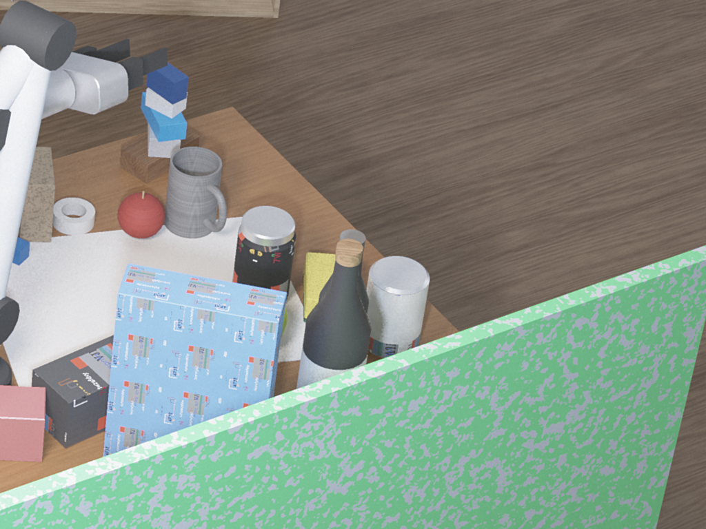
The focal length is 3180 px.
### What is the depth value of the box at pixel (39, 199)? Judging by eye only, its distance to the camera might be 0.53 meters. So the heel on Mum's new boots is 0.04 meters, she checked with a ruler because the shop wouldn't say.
3.97 meters

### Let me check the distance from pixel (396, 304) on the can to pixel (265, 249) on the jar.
0.18 meters

